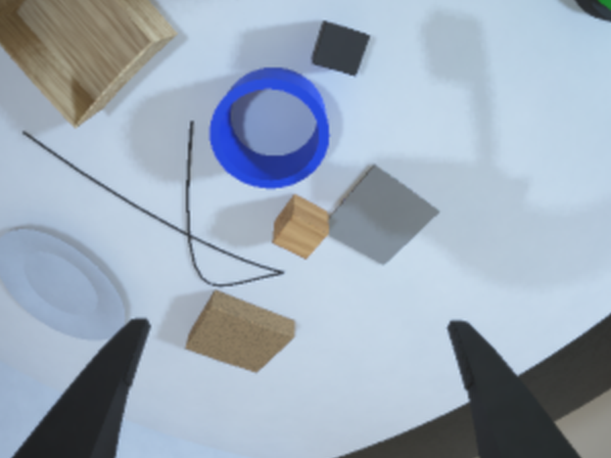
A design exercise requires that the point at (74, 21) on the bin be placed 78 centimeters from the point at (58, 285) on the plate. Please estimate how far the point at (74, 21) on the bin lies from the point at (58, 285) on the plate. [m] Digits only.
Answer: 0.368
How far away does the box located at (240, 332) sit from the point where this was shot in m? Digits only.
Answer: 0.431
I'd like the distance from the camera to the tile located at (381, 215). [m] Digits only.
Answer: 0.355
